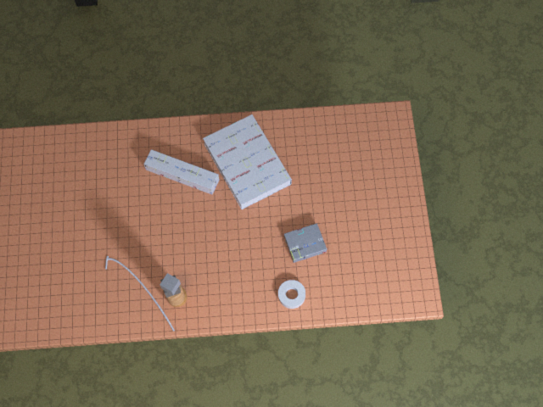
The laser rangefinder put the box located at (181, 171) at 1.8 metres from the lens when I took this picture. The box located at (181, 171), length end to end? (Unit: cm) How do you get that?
Distance: about 180.0 cm (your figure)
Edge pixels: (147, 159), (217, 185)
Size in the image = sqrt((217 - 147)^2 + (185 - 159)^2) = 75 px
Focal length: about 820 px
Actual size = distance * size in the image / focal length = 180.0 * 75 / 820 = 16.5 cm
